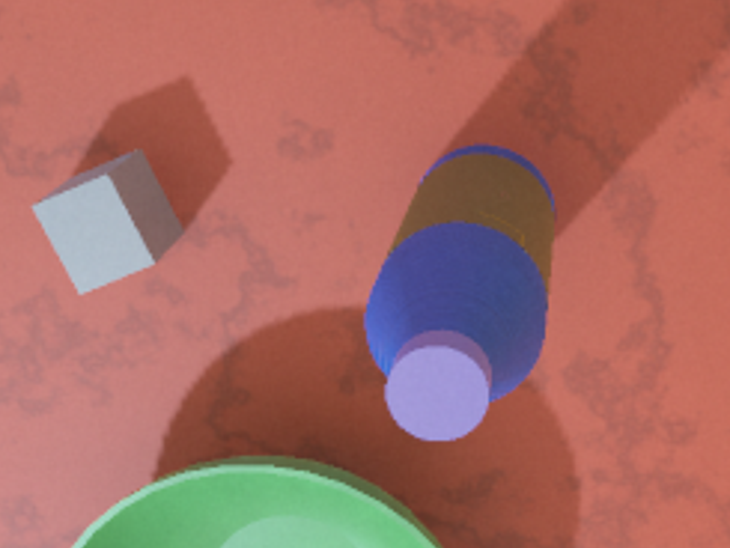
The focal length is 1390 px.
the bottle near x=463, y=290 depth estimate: 43.3 centimetres
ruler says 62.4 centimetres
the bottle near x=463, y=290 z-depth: 62.4 centimetres
